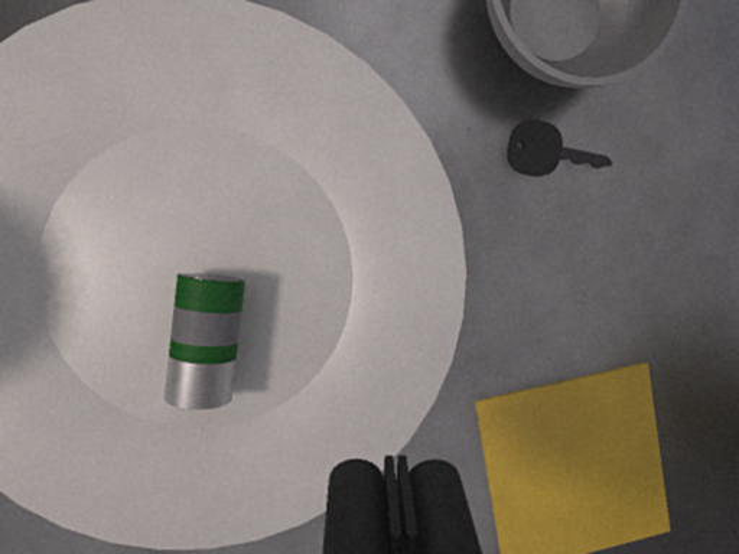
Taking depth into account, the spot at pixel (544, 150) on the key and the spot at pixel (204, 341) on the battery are 16.9 centimetres apart.
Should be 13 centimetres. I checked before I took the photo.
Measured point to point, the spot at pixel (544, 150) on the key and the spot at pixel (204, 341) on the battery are 13 centimetres apart.
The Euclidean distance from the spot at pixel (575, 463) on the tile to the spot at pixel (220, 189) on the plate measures 16.1 centimetres.
